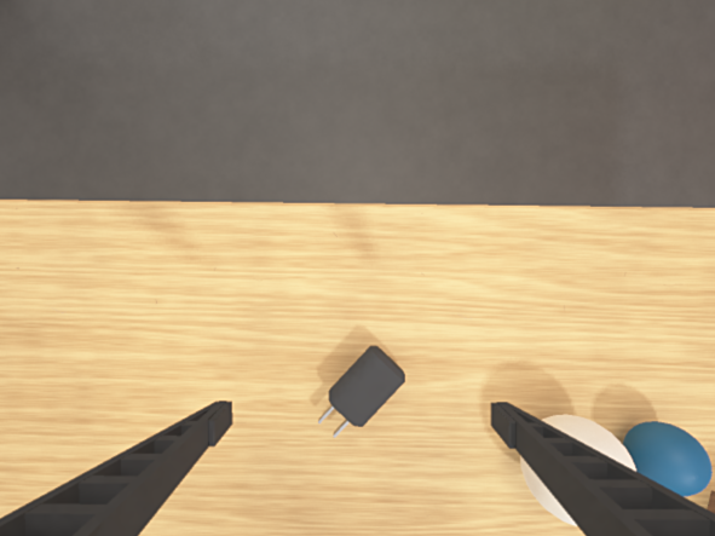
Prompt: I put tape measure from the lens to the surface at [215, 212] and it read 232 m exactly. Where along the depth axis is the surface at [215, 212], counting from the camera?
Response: It looks closer to 232 mm, so I'd double-check that 232 m.

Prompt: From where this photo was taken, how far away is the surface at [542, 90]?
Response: 929 mm

